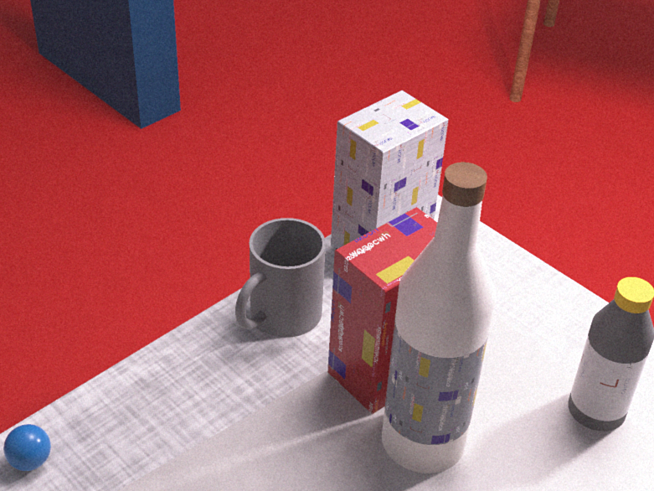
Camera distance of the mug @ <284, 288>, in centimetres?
The distance between the lens and the mug @ <284, 288> is 98.7 cm.

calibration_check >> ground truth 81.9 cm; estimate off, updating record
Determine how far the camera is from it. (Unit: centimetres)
The mug @ <284, 288> has a depth from the camera of 81.9 cm.

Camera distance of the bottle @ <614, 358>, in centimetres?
The depth of the bottle @ <614, 358> is 74.2 cm.

